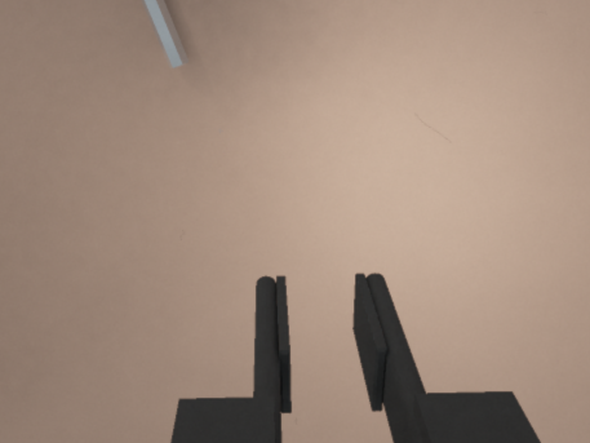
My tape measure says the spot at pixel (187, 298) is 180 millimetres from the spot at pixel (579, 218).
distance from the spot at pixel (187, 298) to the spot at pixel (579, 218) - 180 millimetres
